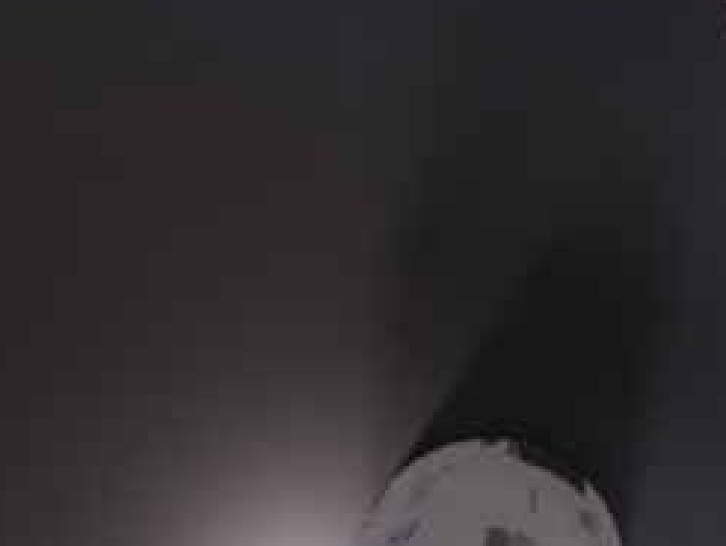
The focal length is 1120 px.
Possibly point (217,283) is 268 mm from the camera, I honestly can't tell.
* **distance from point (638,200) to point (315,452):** 83 mm
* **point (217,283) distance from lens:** 235 mm
